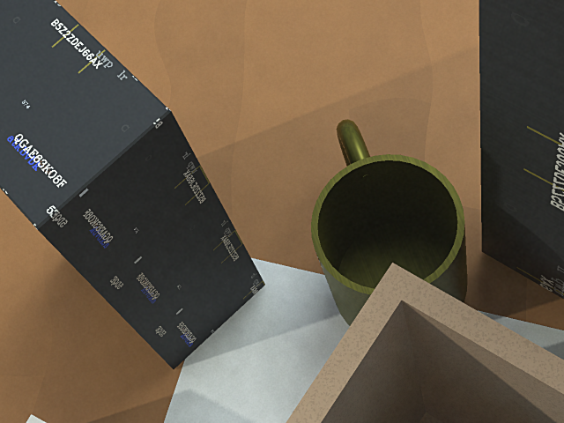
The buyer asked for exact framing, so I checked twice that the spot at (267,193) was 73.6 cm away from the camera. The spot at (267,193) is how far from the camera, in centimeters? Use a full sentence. Along the camera's viewing axis, the spot at (267,193) is 73.6 cm out.
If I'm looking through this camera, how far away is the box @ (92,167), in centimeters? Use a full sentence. The distance from the camera to the box @ (92,167) is 49.1 cm.
